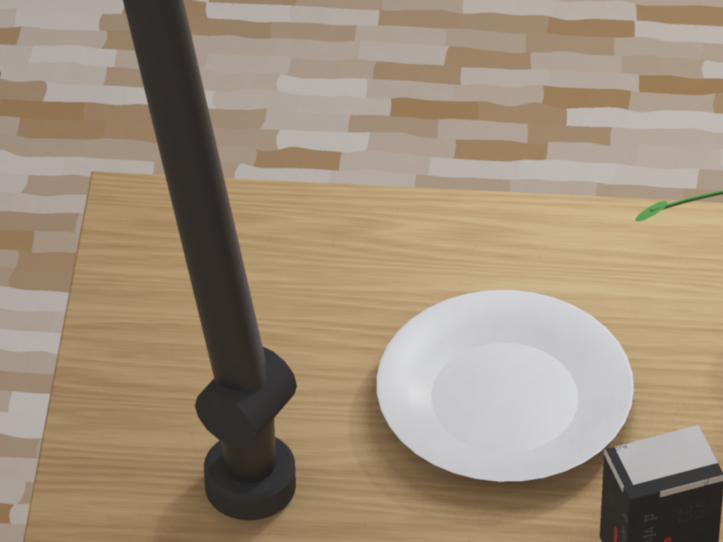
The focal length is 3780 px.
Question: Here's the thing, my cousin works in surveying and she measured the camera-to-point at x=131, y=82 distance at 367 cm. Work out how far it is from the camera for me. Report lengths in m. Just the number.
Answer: 3.67

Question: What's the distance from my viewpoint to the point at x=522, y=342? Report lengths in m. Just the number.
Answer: 2.73

